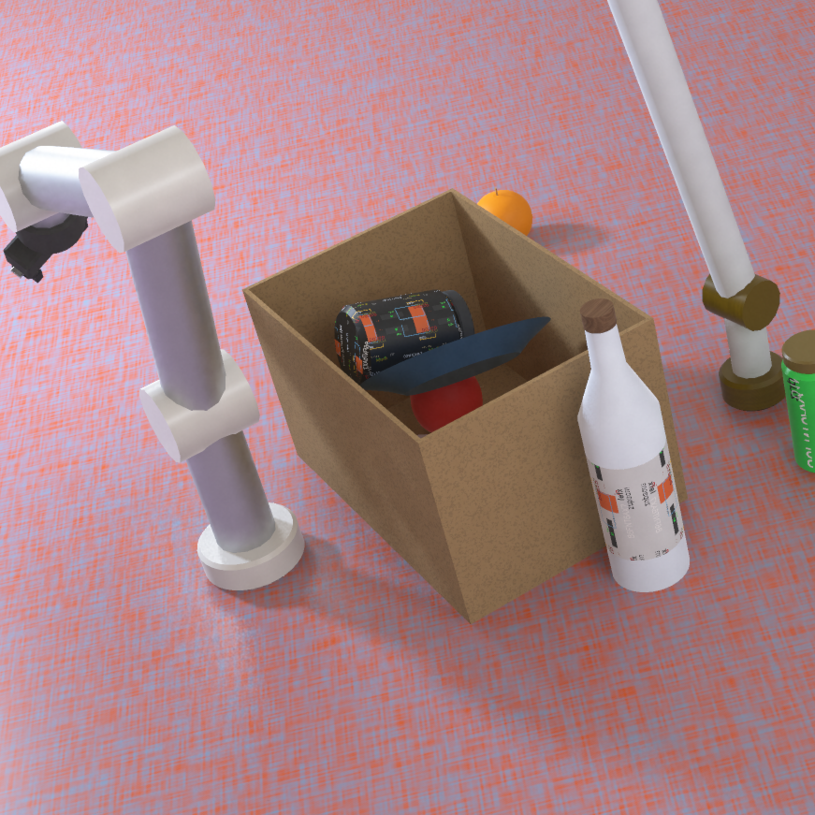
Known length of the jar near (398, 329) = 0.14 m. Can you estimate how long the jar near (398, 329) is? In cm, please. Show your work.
True size ~ 14.0 cm (given)
Answer: 14.0 cm
